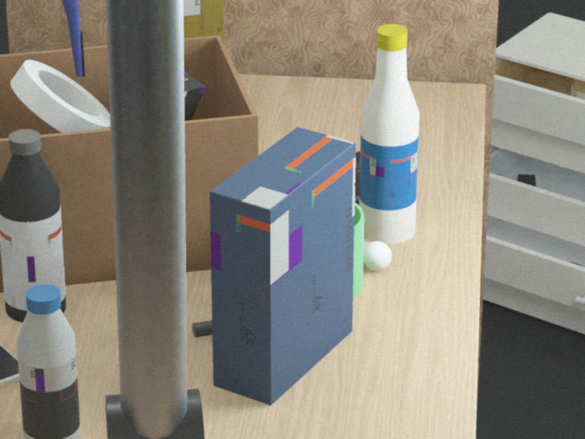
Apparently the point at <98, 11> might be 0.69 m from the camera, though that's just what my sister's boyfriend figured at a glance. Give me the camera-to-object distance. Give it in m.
2.62 m

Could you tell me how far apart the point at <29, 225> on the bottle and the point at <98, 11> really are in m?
0.62 m

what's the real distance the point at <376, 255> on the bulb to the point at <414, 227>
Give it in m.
0.1 m

